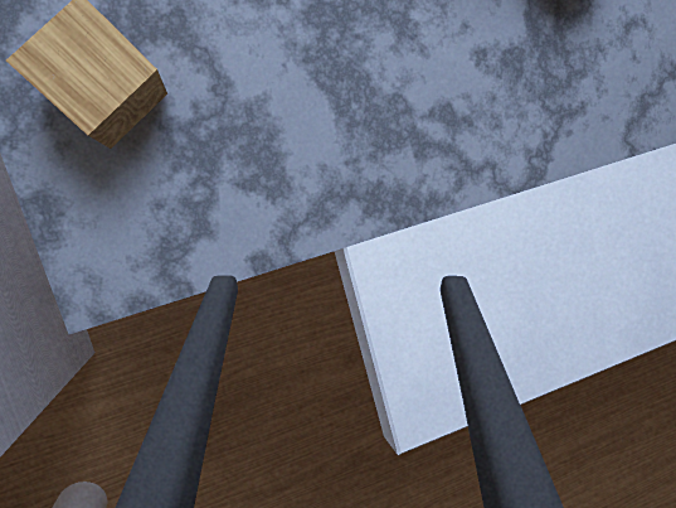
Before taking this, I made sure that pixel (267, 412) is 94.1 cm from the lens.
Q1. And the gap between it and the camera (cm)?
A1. 94.1 cm

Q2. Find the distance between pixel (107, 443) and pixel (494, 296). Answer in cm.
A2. 85.5 cm

